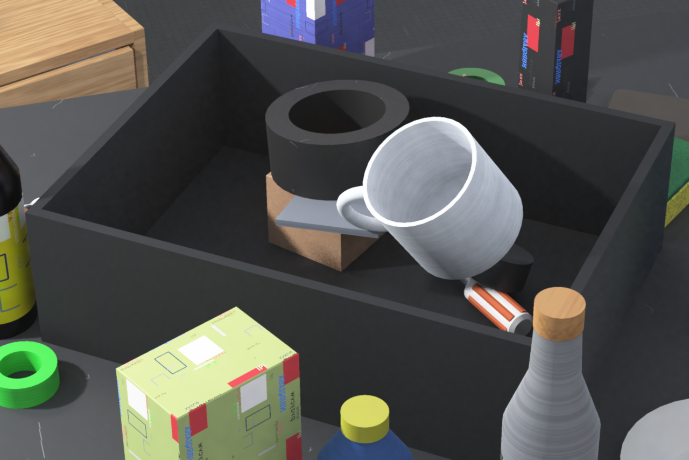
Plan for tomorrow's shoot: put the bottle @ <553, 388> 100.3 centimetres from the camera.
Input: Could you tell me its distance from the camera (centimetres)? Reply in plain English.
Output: Roughly 115.1 centimeters from the viewpoint.
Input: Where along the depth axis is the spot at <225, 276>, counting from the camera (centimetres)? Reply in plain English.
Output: It's 135.5 centimeters away.
